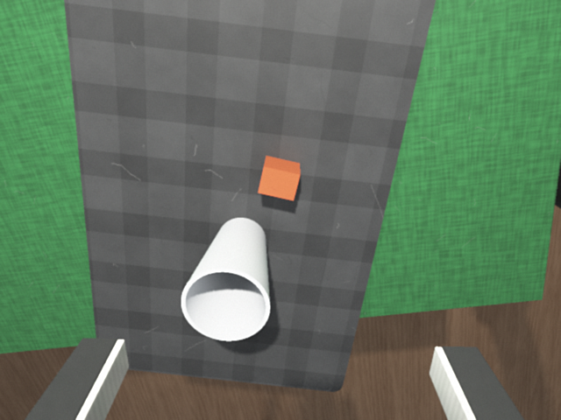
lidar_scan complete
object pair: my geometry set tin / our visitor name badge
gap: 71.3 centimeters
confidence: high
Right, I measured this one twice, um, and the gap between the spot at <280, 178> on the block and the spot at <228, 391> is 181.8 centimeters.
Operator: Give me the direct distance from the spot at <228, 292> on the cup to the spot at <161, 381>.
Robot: approximately 176.6 centimeters
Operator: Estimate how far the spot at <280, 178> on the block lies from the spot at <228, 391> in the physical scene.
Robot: 181.8 centimeters
